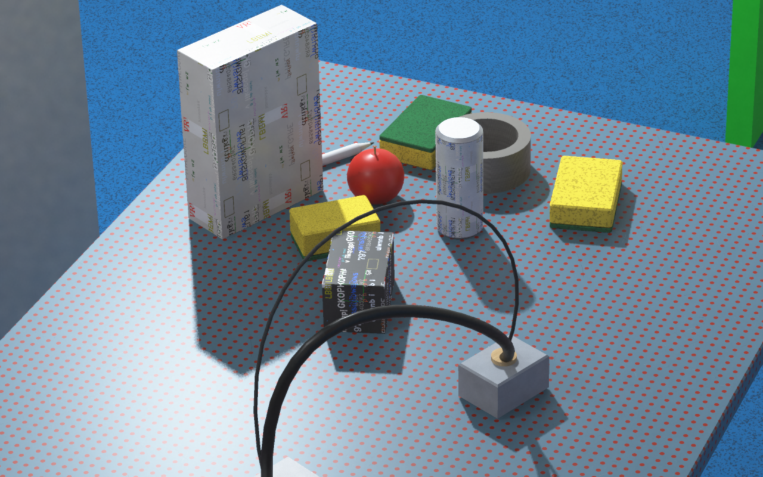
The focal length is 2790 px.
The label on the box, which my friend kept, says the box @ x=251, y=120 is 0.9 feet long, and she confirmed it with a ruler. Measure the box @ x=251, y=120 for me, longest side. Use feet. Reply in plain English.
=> 0.9 feet end to end.
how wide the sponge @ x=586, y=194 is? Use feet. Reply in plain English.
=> 0.3 feet
